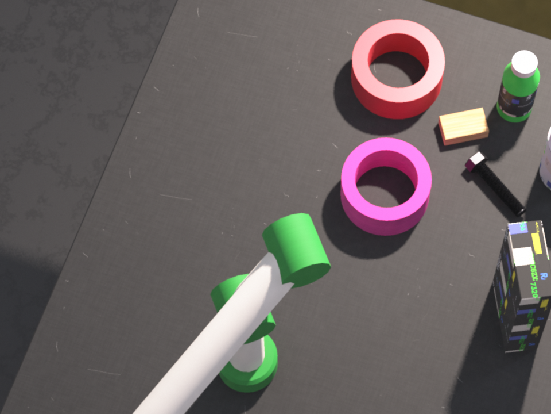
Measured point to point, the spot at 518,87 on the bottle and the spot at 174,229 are 0.45 m apart.
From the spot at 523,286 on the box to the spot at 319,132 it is 0.39 m.
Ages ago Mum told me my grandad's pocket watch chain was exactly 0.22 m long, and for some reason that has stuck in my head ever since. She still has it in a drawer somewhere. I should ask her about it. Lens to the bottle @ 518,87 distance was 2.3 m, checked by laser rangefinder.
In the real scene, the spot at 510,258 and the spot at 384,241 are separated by 0.22 m, point to point.
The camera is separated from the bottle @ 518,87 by 2.3 m.
